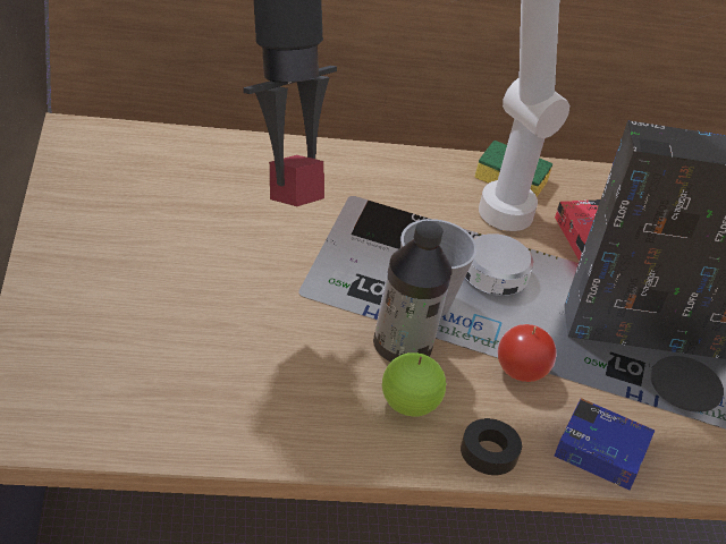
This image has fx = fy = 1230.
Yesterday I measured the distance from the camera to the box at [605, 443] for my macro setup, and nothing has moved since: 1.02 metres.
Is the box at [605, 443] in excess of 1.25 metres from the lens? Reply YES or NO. NO
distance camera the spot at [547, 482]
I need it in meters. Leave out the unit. 1.01
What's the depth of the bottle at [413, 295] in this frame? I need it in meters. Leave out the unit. 1.03
